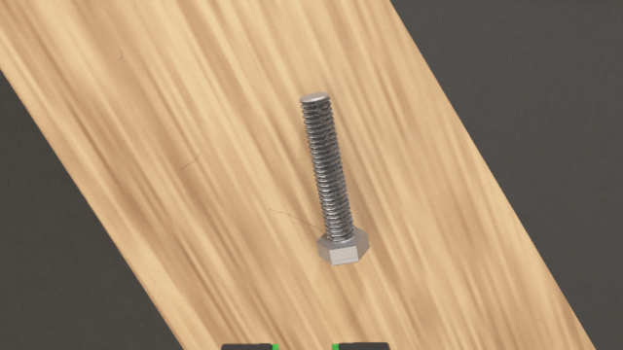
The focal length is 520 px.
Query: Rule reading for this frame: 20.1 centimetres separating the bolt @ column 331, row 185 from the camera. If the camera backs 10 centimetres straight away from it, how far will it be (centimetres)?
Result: 30.1
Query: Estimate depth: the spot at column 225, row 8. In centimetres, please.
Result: 19.2
